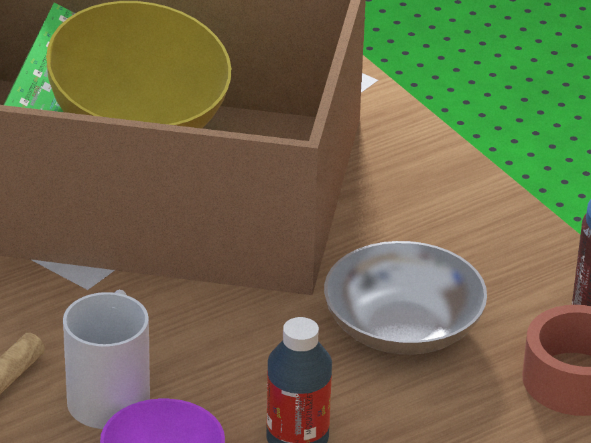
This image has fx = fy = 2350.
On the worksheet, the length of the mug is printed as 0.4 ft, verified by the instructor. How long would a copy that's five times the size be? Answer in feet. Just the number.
2

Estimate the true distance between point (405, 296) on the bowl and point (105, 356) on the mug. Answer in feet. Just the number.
1.2

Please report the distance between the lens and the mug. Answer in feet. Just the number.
7.3

